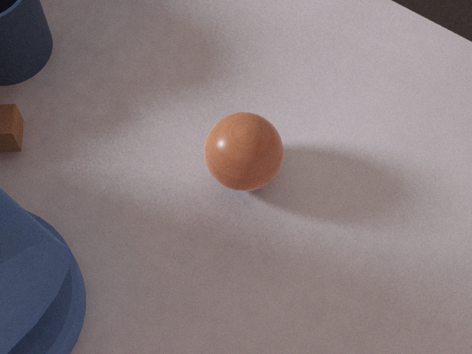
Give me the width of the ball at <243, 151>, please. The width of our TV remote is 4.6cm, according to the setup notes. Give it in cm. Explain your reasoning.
Distance from the camera ≈ 51.4 cm
Opposite edges: (215, 123), (271, 179)
Span in the image = sqrt((271 - 215)^2 + (179 - 123)^2) = 79 px
Focal length ≈ 740 px
Physical span = distance from the camera * span in the image / focal length = 51.4 * 79 / 740 = 5.5 cm
